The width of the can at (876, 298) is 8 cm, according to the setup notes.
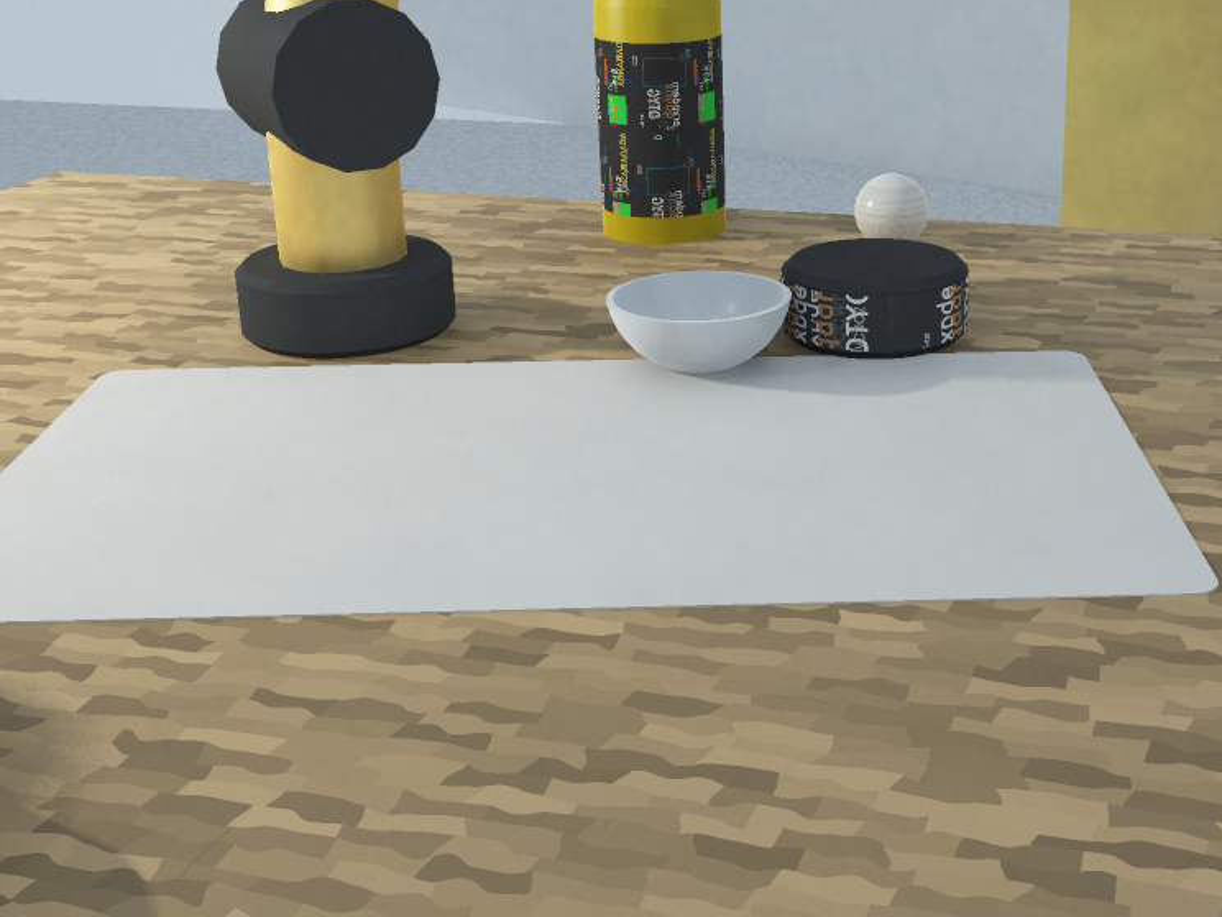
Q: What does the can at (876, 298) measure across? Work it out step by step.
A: Real size = 8.0 cm, as given
There's nothing to calculate: the width is 8.0 cm.
